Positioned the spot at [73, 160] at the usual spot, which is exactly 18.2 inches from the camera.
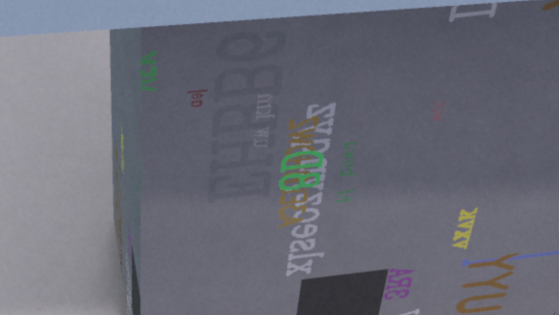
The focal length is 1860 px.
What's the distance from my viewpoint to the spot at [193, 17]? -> ~10.6 inches
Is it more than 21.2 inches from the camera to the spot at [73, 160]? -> nope
